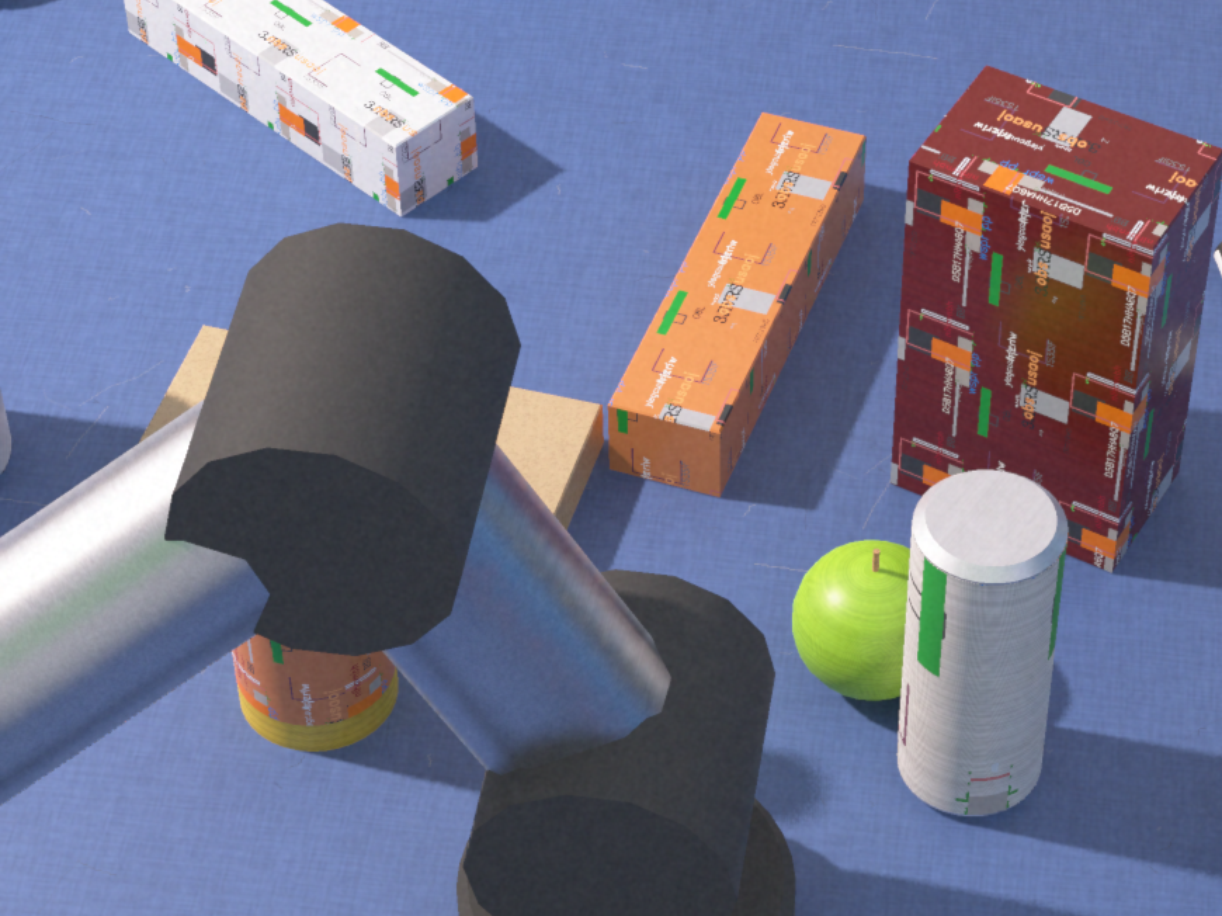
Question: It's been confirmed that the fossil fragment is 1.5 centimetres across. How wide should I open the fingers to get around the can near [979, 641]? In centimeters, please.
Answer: 5.2 centimetres

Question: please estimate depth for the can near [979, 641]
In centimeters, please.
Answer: 117.6 centimetres

